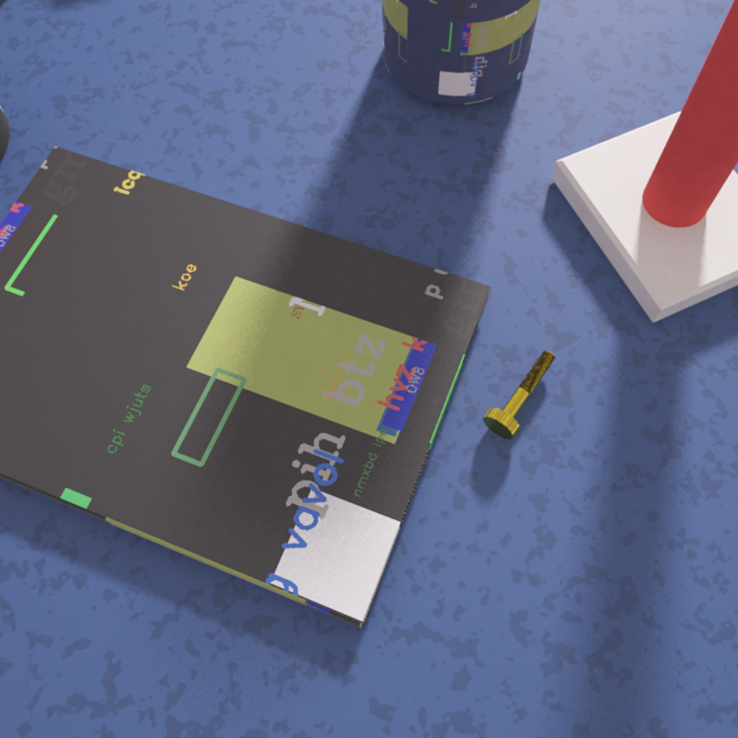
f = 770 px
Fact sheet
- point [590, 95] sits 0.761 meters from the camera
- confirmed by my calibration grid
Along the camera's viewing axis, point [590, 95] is 0.761 meters out.
